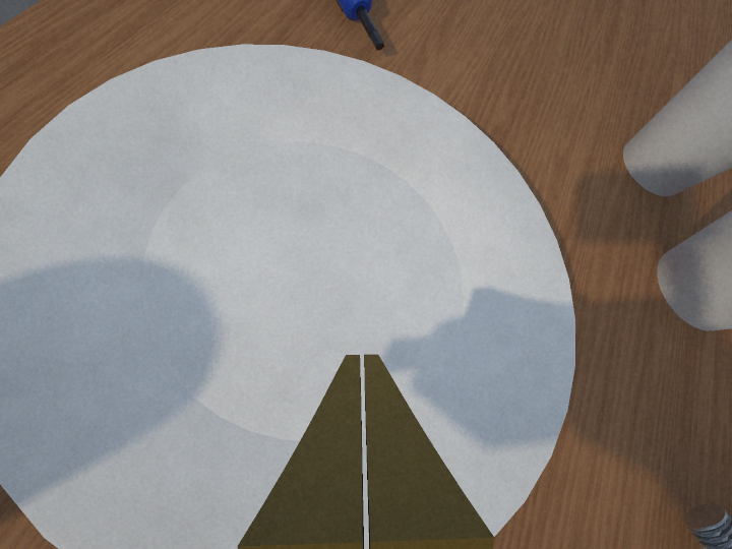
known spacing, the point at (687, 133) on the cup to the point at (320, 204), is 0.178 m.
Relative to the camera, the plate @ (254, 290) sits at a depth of 0.145 m.
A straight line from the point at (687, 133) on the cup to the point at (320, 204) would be 0.178 m long.
